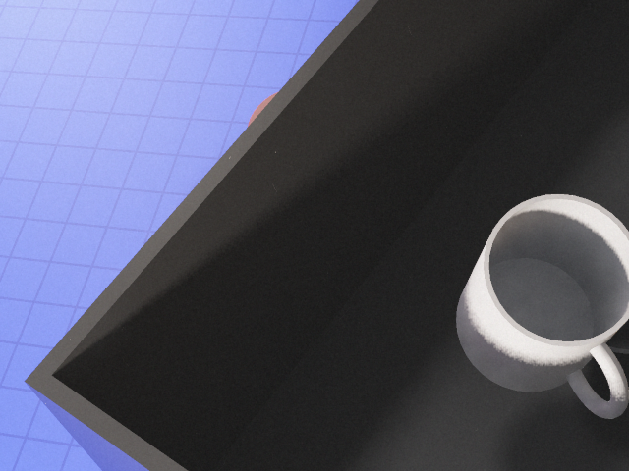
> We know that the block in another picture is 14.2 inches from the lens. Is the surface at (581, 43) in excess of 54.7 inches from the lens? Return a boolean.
False
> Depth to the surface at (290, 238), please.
It's about 36.7 inches away.
